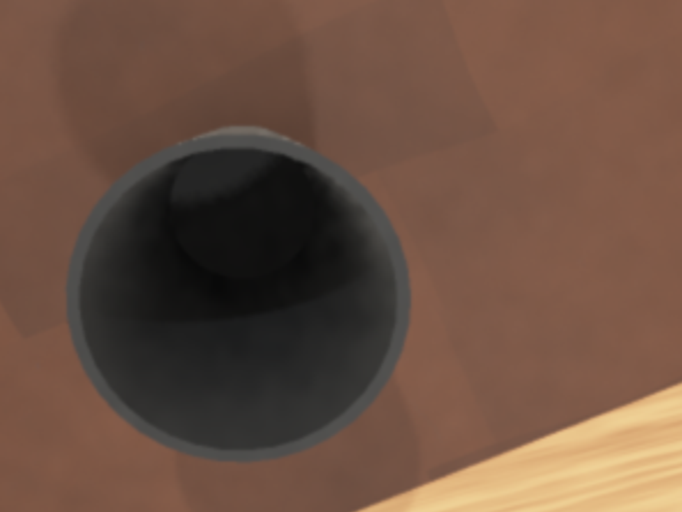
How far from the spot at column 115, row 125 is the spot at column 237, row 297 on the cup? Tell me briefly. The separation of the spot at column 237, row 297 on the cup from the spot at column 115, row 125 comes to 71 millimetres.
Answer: The stated value is 71 millimetres.
